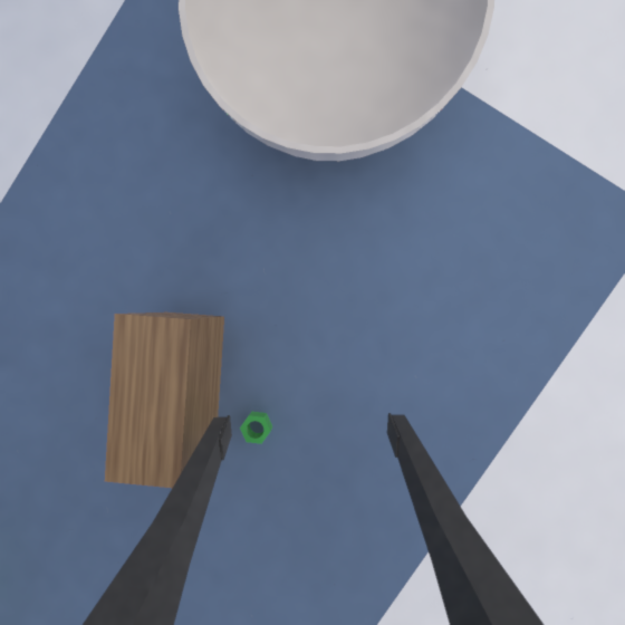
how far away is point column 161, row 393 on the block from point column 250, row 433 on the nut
67 mm

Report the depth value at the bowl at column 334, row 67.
201 mm

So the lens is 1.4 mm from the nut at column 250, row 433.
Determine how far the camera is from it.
Roughly 206 mm. The 1.4 mm figure must have the wrong number or unit.

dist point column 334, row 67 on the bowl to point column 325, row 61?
6 mm

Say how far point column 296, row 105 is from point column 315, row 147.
69 mm

